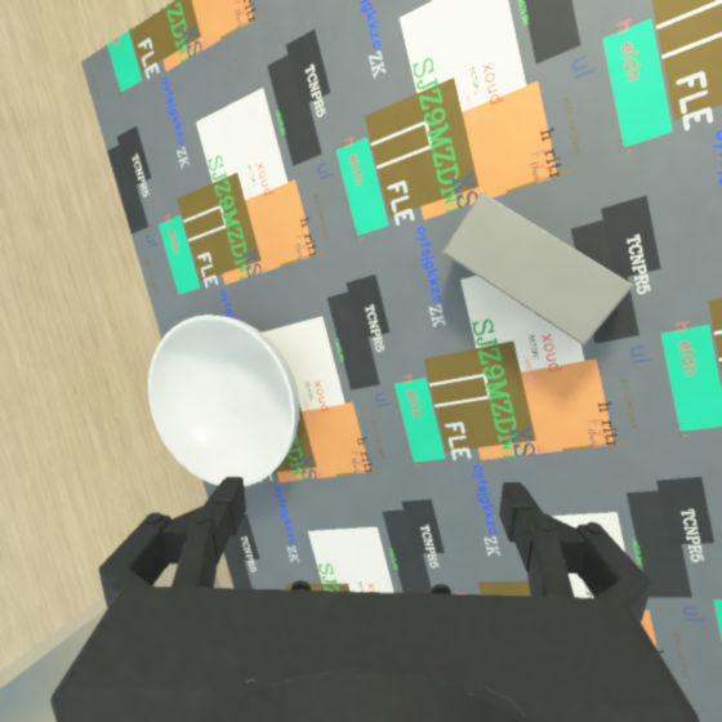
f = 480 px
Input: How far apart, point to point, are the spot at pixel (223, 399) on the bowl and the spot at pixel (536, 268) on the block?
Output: The segment joining the spot at pixel (223, 399) on the bowl and the spot at pixel (536, 268) on the block has a length of 314 mm.
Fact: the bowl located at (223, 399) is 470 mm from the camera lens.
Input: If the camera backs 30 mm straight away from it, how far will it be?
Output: That would be 500 mm.
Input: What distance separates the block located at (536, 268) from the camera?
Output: The block located at (536, 268) is at a depth of 305 mm.
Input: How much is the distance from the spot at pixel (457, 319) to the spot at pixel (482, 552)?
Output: The straight-line distance between the spot at pixel (457, 319) and the spot at pixel (482, 552) is 197 mm.
